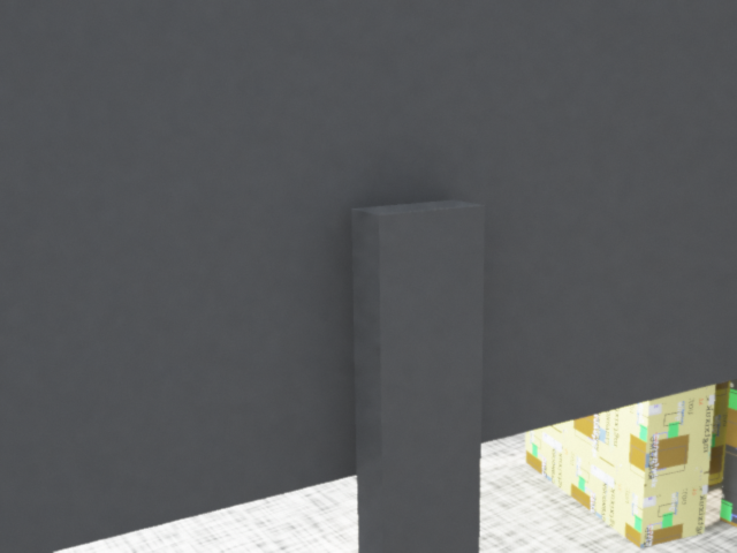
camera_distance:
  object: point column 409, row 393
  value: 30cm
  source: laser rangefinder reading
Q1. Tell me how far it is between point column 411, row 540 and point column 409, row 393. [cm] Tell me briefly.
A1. A string stretched from point column 411, row 540 to point column 409, row 393 would measure 5.8 cm.

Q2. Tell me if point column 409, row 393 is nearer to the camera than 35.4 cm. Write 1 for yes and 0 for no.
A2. 1

